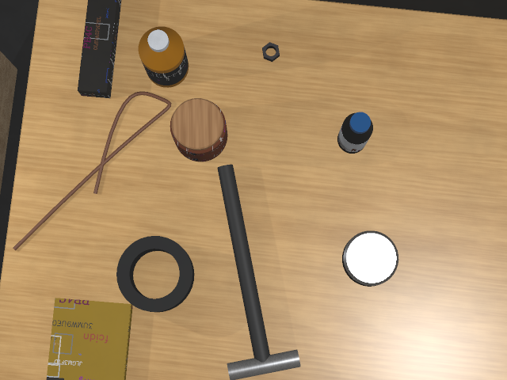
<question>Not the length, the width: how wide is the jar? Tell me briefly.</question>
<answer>9 centimeters, roughly.</answer>
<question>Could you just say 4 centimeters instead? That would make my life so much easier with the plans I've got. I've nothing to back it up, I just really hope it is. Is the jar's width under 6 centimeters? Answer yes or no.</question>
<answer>No.</answer>
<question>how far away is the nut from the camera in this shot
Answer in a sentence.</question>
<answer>The nut sits about 168 centimeters away.</answer>
